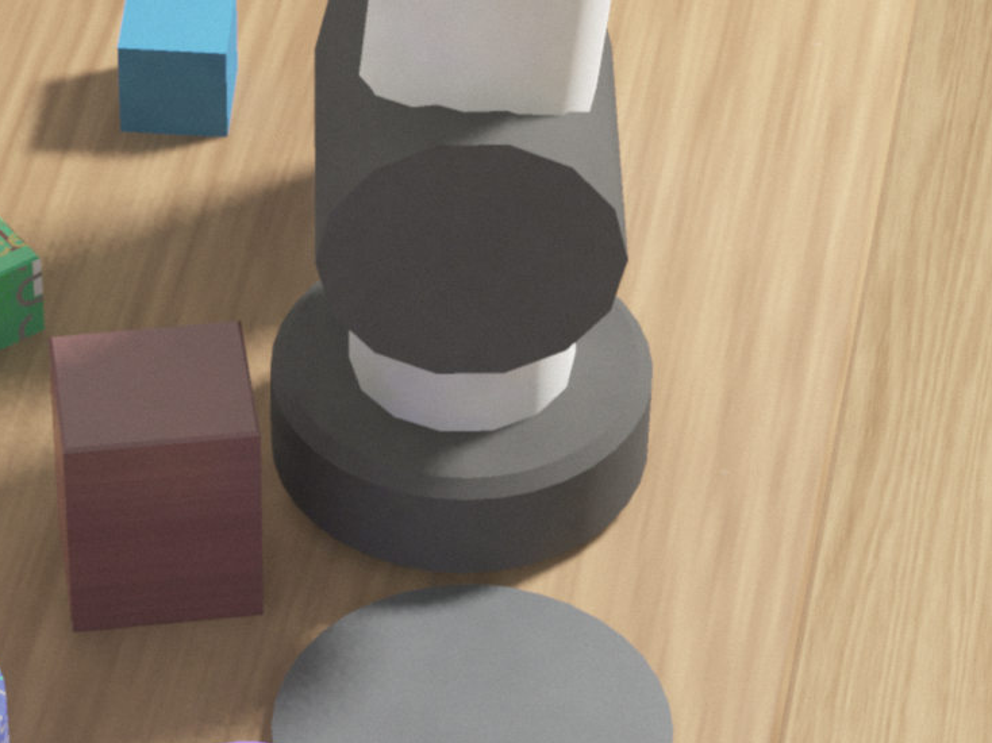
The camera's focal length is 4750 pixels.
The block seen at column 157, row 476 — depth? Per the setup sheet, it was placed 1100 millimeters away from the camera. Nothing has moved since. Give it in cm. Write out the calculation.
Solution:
Distance from the camera: about 110.0 cm (your figure)
No estimate is needed, so the answer is 110.0 cm.
